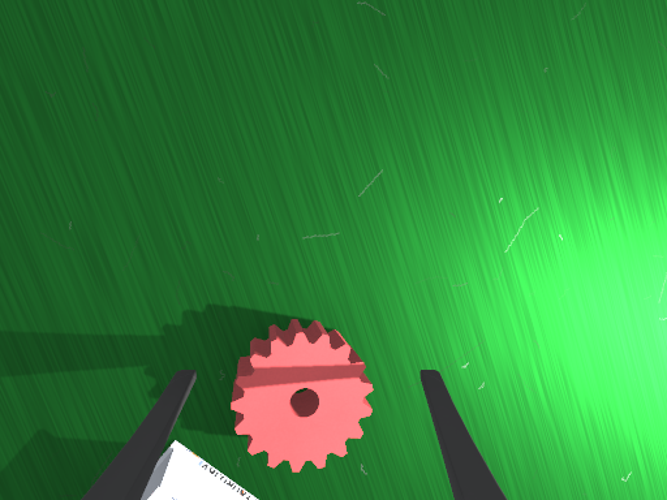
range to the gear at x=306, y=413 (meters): 0.152
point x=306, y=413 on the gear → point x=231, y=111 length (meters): 0.115
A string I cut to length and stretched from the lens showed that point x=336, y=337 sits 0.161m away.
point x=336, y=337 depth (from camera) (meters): 0.161
